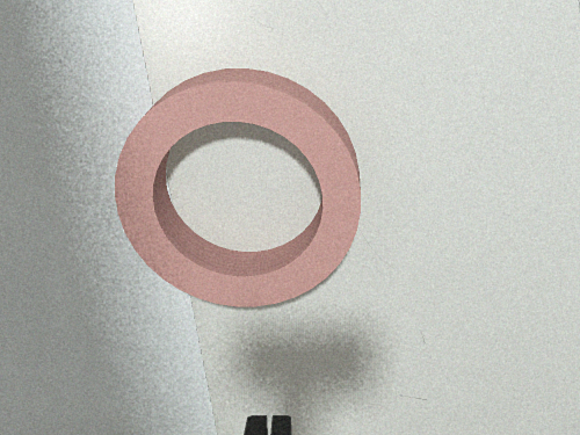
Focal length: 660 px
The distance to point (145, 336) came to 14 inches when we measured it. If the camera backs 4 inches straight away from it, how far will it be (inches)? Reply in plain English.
Going by the figure you gave, it's 18 inches.
